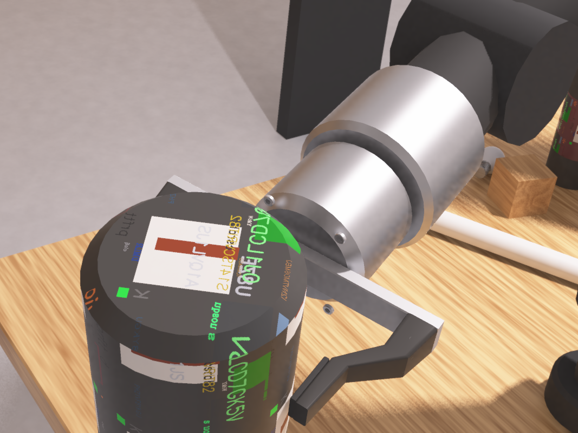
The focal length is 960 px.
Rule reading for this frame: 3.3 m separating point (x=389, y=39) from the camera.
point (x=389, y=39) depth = 3.3 m
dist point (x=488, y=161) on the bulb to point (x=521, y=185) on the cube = 0.078 m
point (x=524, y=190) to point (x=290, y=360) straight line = 0.746 m
